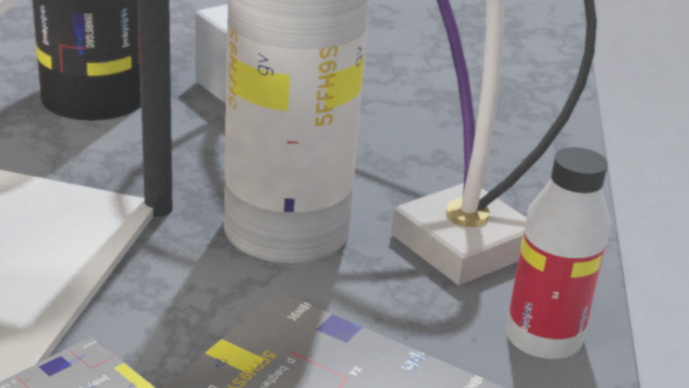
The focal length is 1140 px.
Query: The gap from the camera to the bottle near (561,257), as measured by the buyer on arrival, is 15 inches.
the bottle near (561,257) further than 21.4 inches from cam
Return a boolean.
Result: false
